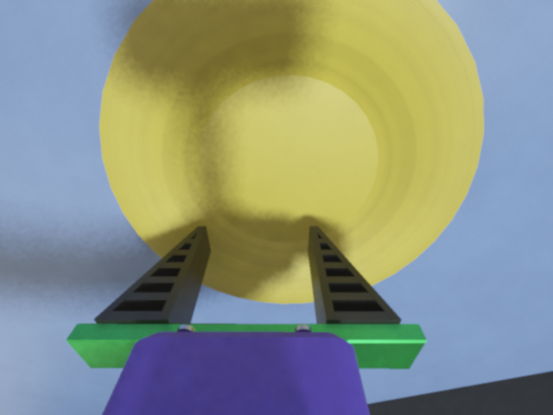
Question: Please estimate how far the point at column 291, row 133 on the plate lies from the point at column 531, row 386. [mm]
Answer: 306 mm.

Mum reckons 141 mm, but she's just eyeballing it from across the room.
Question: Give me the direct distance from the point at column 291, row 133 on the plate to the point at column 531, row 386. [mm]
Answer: 306 mm.

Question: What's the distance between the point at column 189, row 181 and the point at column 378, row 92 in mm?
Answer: 89 mm.

